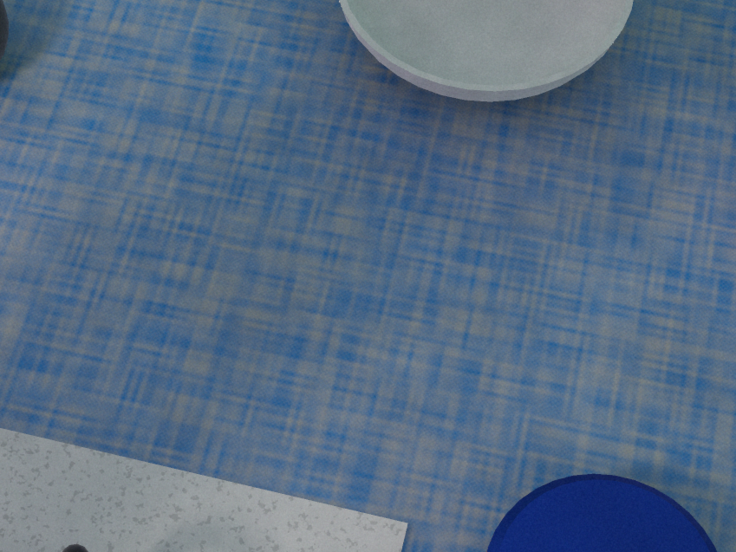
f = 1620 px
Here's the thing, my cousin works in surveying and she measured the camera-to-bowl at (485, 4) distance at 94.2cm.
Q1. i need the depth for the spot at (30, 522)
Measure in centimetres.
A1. 76.9

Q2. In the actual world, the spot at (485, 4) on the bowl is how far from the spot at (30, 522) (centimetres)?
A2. 39.7

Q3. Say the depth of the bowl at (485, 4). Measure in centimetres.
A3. 94.2

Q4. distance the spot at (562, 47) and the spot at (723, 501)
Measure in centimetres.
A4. 28

